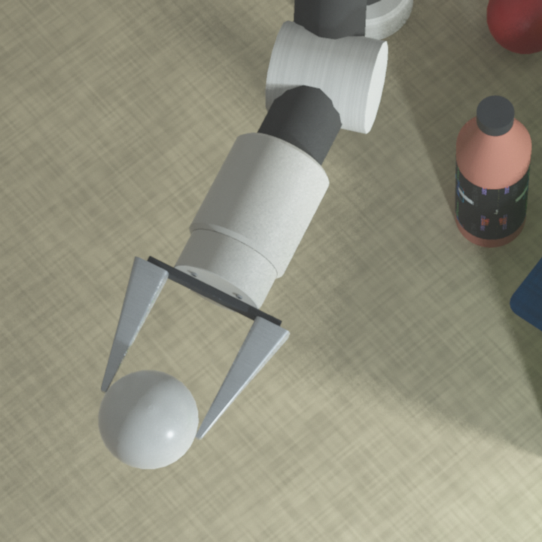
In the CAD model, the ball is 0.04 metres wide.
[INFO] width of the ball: 0.04 metres
